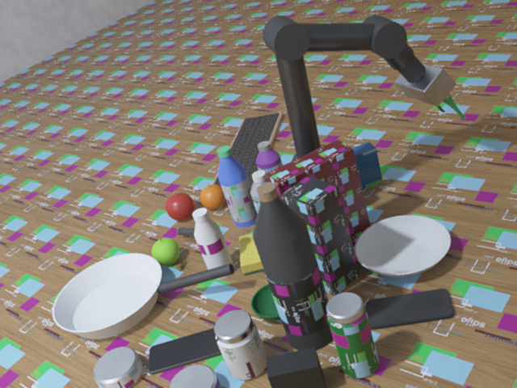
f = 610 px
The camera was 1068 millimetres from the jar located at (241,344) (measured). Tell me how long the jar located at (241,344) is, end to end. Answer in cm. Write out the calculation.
Depth ≈ 106.8 cm (from the question)
Edges: (227, 312), (253, 377)
Apparent size = sqrt((253 - 227)^2 + (377 - 312)^2) = 70 px
Actual size = depth * apparent size / focal length = 106.8 * 70 / 610 = 12.3 cm
